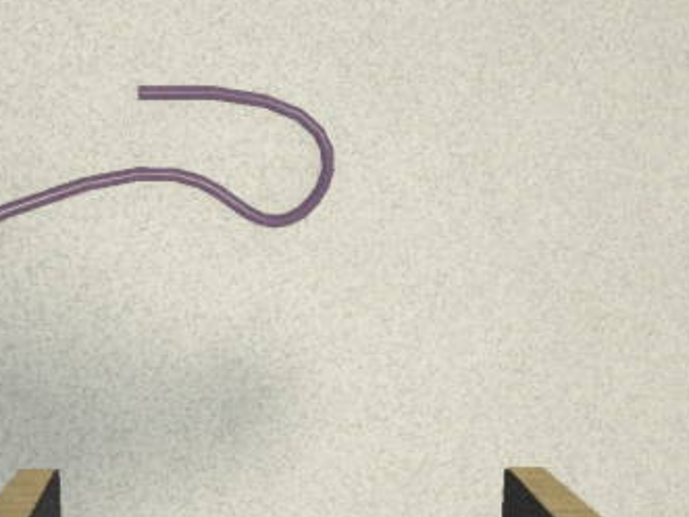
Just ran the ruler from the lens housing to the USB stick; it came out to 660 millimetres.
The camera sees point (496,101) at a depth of 328 millimetres.
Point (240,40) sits 279 millimetres from the camera.
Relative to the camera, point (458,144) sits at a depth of 318 millimetres.
